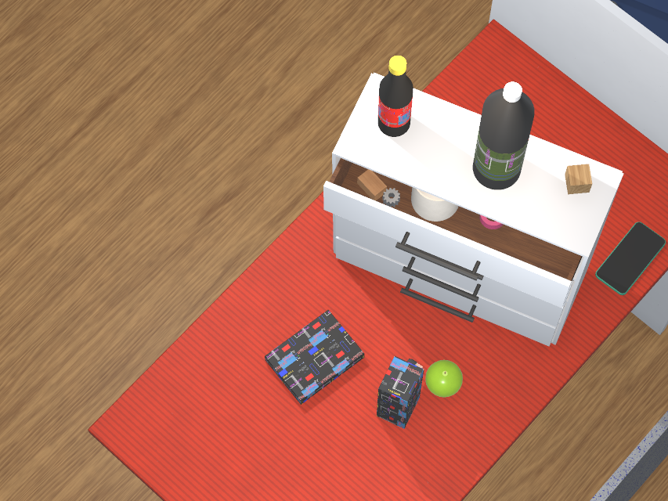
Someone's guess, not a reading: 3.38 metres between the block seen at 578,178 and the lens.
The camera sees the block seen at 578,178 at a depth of 3.02 metres.
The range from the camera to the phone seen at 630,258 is 3.53 metres.
